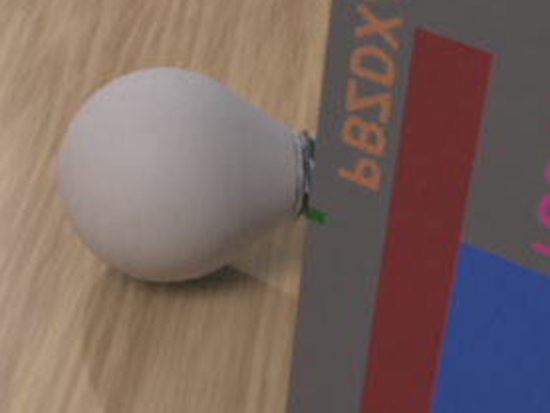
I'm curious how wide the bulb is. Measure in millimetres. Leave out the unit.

33

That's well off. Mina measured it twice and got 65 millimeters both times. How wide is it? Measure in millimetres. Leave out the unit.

65

